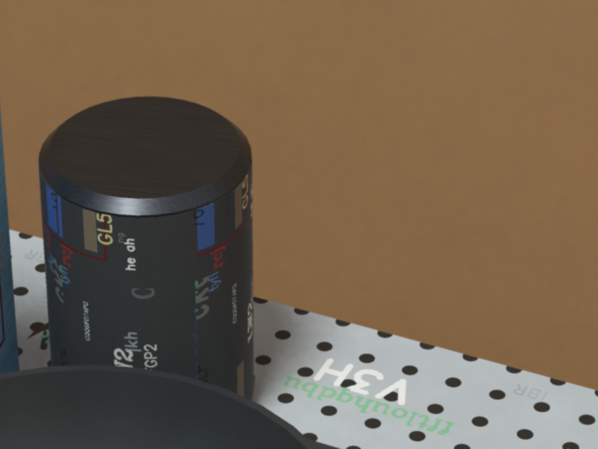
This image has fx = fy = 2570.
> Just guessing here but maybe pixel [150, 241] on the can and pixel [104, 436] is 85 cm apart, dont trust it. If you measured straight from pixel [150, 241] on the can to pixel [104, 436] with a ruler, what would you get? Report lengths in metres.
~0.07 m
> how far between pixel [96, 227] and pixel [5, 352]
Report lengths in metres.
~0.064 m
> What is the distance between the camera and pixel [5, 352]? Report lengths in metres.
~0.9 m
